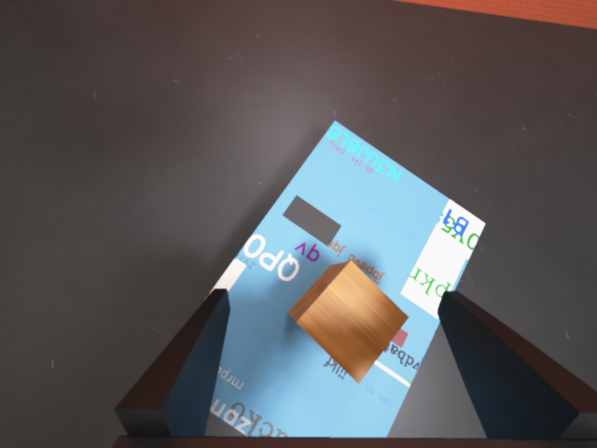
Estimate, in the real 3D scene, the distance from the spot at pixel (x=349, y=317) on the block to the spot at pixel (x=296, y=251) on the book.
0.054 metres

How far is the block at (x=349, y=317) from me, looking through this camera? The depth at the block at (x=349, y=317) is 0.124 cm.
0.124 cm can't be right. It looks like about 0.124 metres.

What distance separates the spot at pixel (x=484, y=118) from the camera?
0.243 metres

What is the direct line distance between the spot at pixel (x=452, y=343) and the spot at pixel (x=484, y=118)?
0.22 metres

